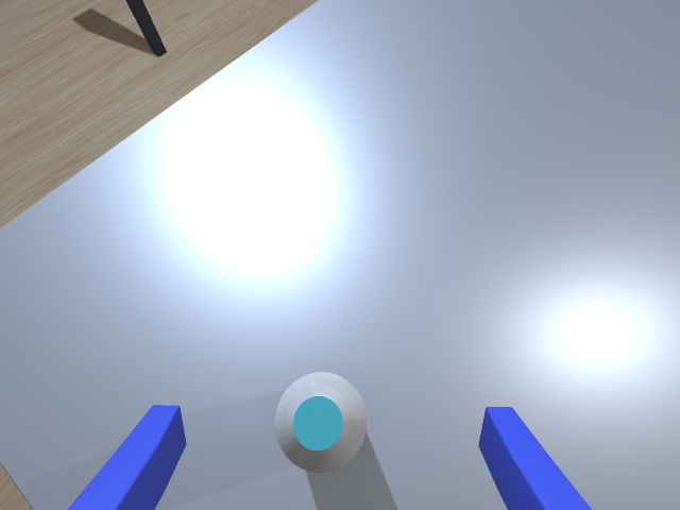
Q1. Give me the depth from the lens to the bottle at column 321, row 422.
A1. 222 mm.

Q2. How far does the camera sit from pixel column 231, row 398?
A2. 385 mm.

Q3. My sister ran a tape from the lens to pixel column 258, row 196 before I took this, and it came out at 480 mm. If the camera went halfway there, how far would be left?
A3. 240 mm.

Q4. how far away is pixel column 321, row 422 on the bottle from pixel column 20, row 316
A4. 401 mm.

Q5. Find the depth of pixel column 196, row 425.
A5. 376 mm.

